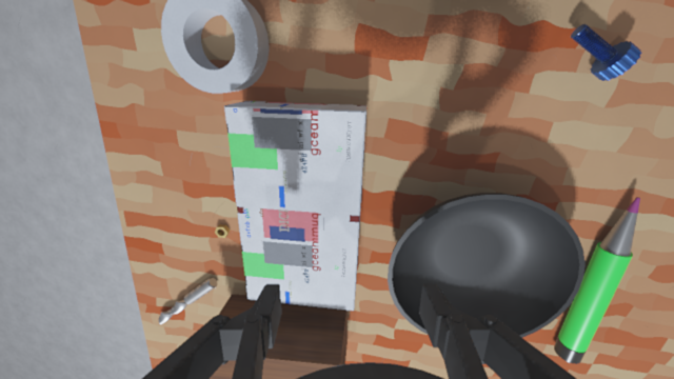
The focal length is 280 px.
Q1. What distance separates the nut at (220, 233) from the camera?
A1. about 237 mm

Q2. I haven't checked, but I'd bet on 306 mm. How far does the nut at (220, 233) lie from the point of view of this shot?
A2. about 237 mm

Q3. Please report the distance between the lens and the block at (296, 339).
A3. about 216 mm

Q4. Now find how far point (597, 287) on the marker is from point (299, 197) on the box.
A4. about 217 mm

